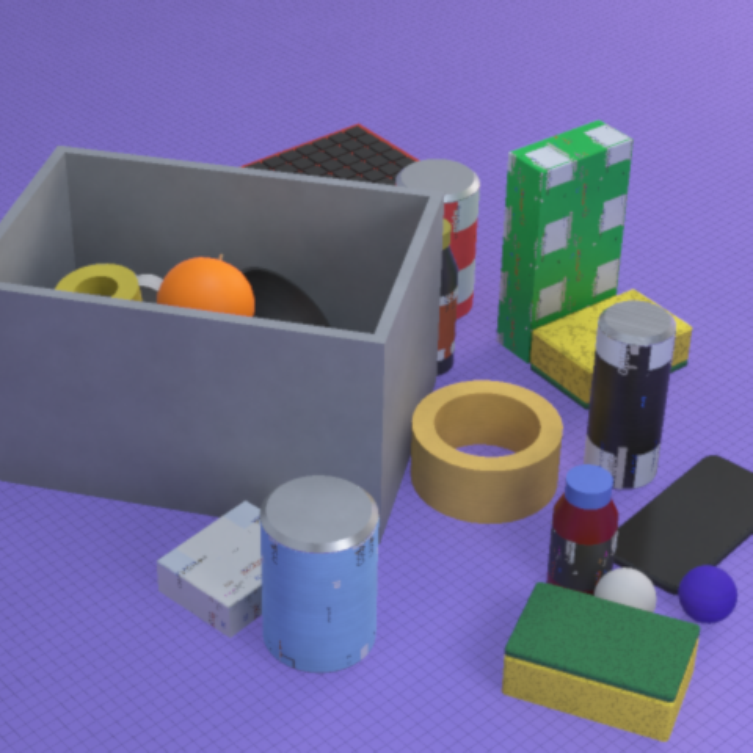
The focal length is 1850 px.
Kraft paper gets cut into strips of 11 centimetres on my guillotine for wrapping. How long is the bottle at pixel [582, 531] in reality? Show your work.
Depth ≈ 121.2 cm
Edge pixels: (577, 590), (591, 465)
Span in the image = √((591 − 577)² + (590 − 465)²) = 126 px
Actual span = depth × span in the image ÷ focal length = 121.2 × 126 ÷ 1850 = 8.3 cm
